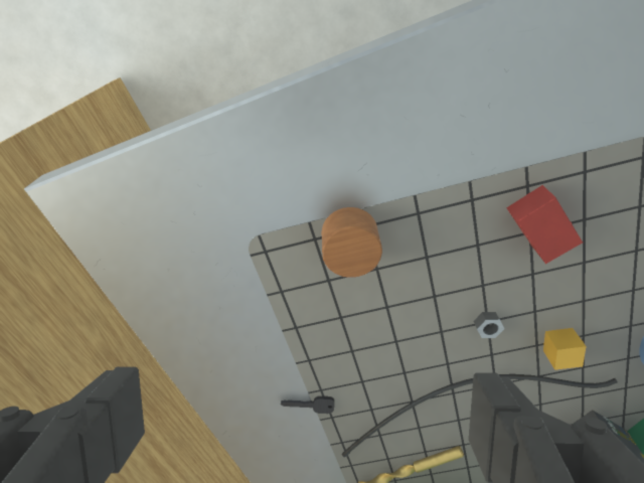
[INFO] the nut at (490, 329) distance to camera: 38 centimetres
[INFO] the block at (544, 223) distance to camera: 31 centimetres
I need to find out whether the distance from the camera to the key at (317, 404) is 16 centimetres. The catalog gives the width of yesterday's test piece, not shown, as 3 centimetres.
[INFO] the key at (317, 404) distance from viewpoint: 42 centimetres
